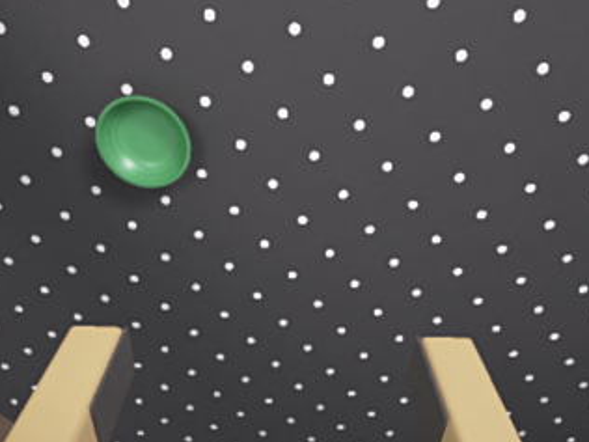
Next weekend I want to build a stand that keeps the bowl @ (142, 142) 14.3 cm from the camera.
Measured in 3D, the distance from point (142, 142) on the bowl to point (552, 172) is 36.8 cm.
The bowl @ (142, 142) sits 41.8 cm from the camera.
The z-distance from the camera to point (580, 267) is 47.6 cm.
